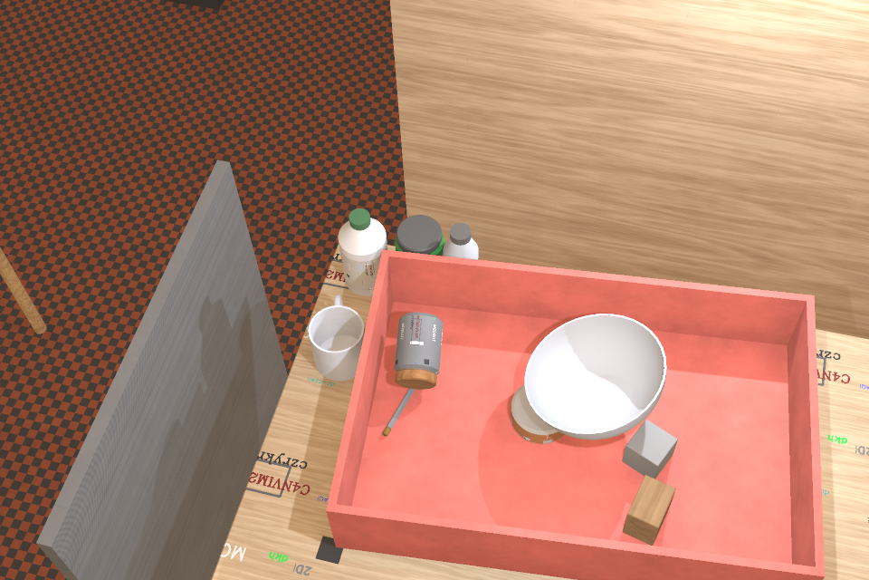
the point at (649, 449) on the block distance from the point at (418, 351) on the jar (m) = 0.34
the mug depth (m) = 1.69
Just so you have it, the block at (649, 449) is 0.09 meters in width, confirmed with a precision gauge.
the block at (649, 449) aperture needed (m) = 0.09
